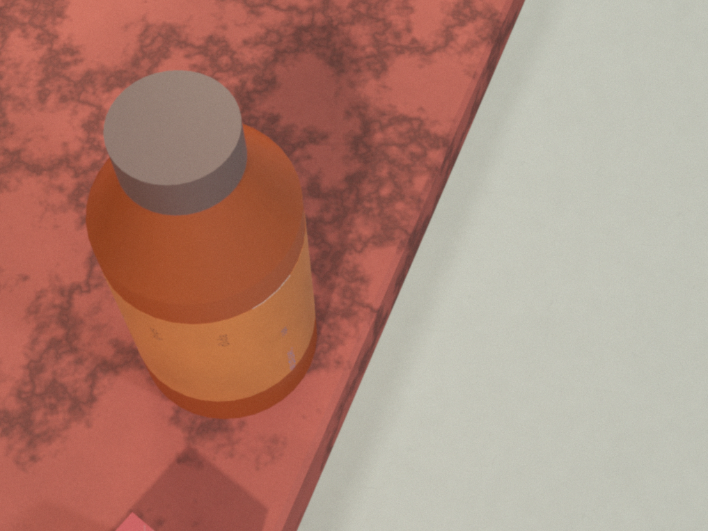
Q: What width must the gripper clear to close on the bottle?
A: It's about 2 inches across.
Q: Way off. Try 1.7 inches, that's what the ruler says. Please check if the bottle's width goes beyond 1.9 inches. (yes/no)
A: no
